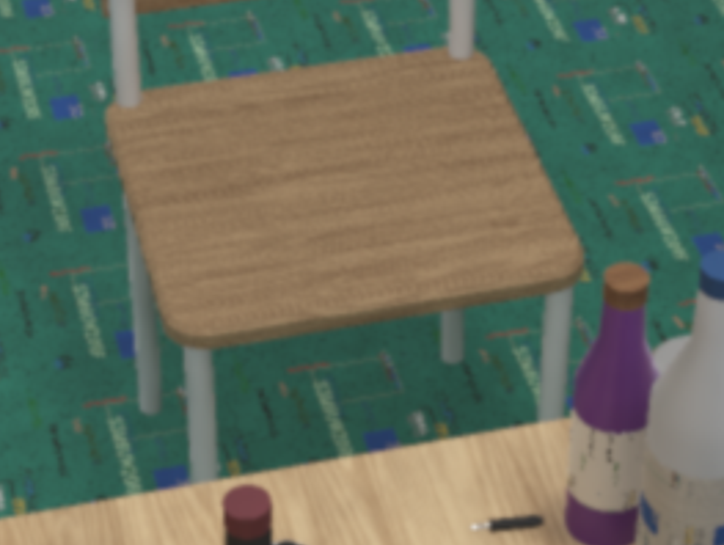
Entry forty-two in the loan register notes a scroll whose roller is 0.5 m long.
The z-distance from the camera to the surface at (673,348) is 1.85 m.
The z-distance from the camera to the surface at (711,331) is 1.64 m.
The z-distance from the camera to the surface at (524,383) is 3.18 m.
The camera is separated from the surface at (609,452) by 1.79 m.
